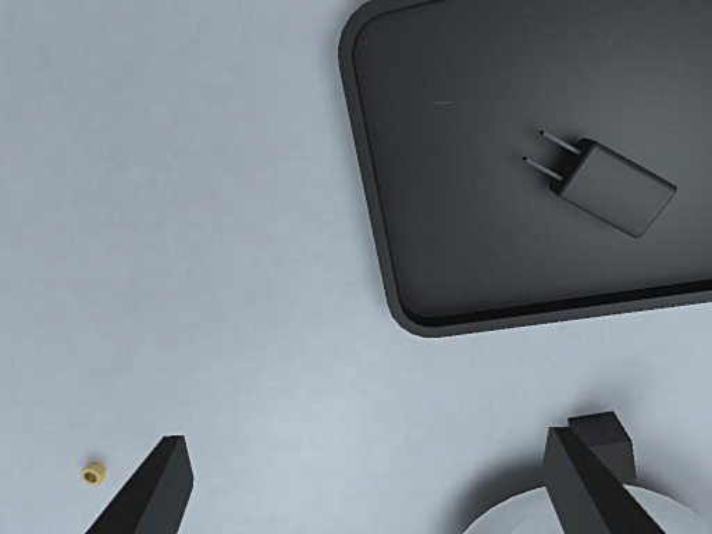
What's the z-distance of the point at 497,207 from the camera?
23.4 cm
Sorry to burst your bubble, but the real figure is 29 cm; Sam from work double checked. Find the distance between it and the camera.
29 cm
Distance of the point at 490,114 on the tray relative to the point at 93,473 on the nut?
40 cm
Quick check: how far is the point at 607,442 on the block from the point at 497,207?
16.5 cm
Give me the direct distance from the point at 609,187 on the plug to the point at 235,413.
29.3 cm
